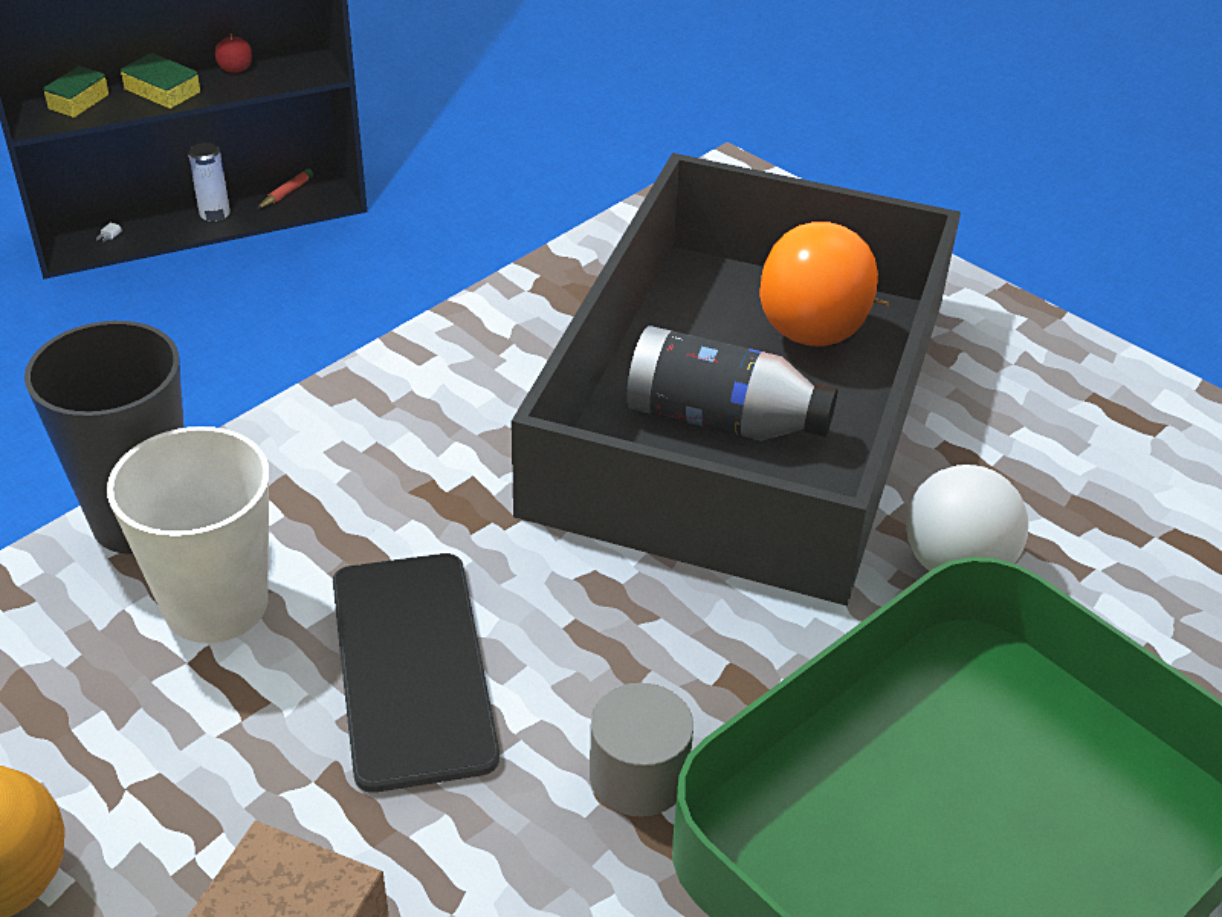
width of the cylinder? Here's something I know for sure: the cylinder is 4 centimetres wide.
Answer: 4 centimetres
